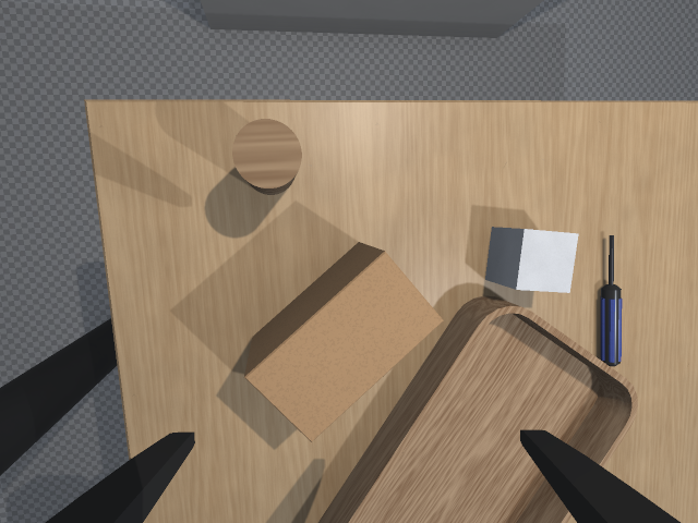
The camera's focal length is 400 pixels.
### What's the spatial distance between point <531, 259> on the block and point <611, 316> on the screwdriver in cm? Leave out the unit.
10.9

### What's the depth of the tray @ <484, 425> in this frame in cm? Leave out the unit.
31.9

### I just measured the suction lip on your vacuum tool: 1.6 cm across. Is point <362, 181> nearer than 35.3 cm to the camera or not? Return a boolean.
true

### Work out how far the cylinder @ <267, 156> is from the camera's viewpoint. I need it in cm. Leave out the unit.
20

